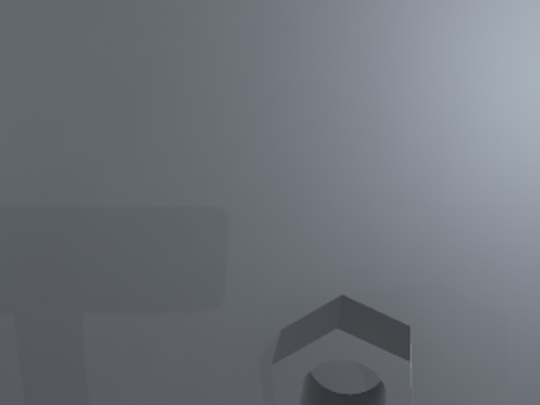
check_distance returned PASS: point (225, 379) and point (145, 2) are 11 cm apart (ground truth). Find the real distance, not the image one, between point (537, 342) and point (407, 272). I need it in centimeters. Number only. 4.3
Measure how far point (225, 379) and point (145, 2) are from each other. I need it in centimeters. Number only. 11
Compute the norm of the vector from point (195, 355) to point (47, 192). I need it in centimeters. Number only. 6.3
